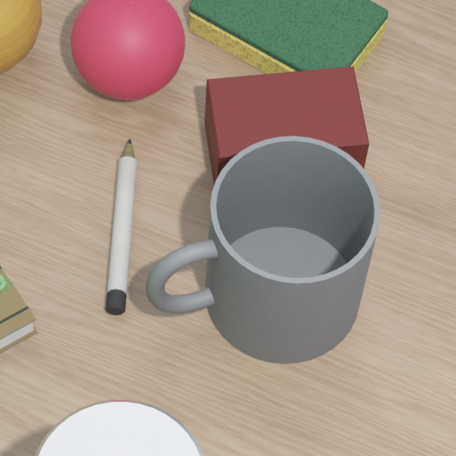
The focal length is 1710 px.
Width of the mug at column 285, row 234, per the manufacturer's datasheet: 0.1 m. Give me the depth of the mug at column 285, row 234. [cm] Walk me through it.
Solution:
Real size = 10.0 cm, as given
Edge pixels: (210, 208), (363, 288)
Apparent size = √((363 - 210)² + (288 - 208)²) = 173 px
Distance = focal length · real size / apparent size = 1710 · 10.0 / 173 = 98.8 cm
